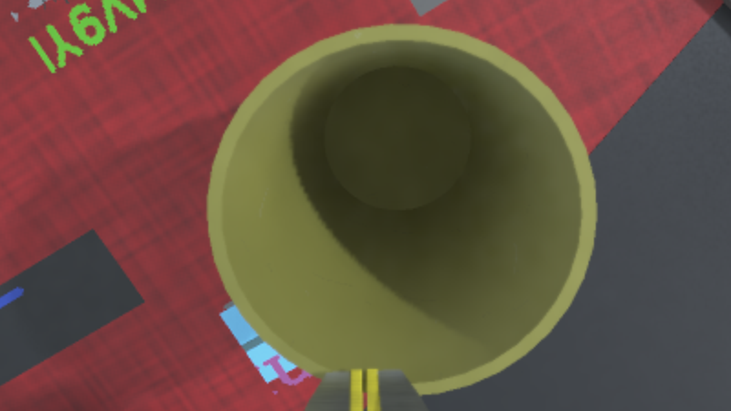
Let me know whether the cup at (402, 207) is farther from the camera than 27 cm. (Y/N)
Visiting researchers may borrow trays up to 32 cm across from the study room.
N.
